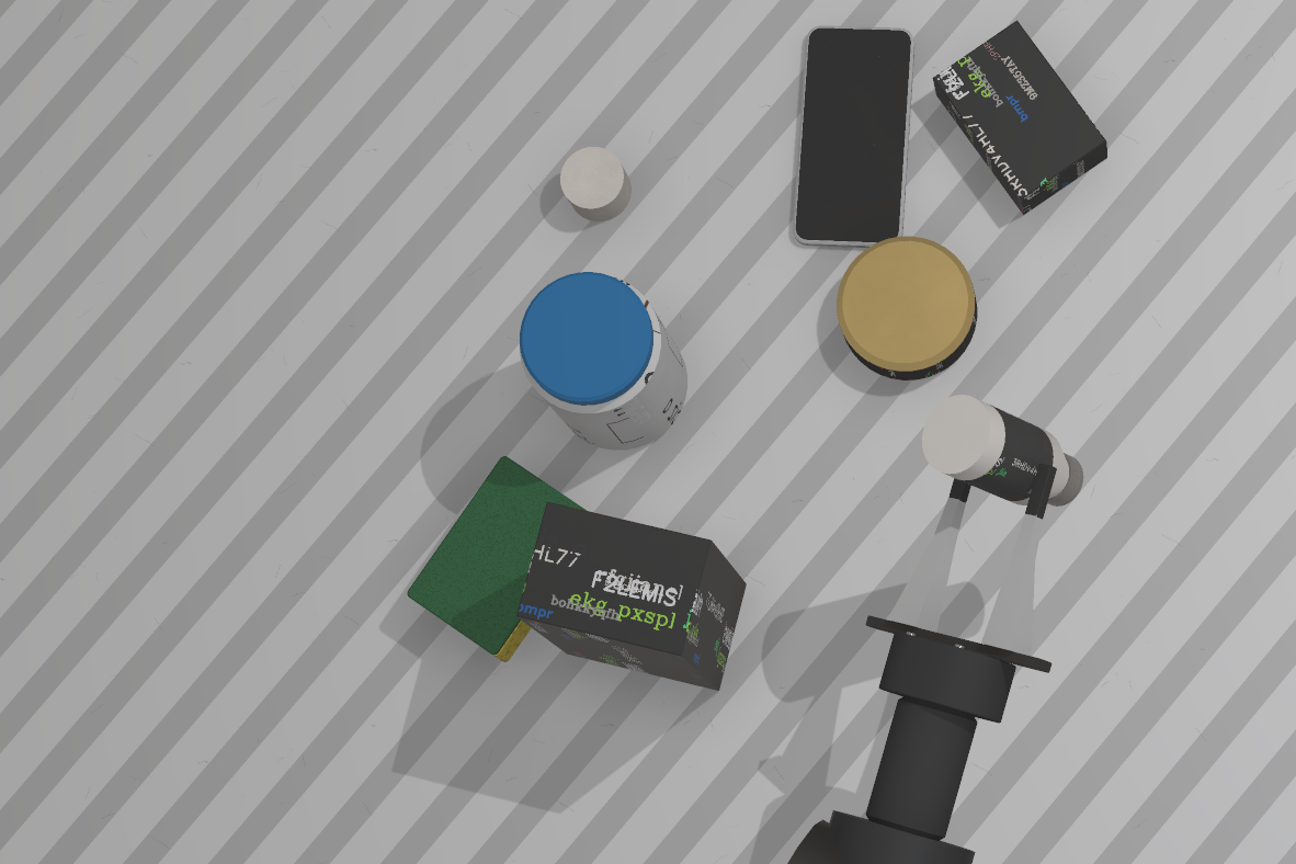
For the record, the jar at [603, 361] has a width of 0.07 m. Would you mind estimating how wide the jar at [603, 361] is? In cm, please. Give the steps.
Real size = 7.0 cm (from the question)
There's nothing to calculate: the width is 7.0 cm.
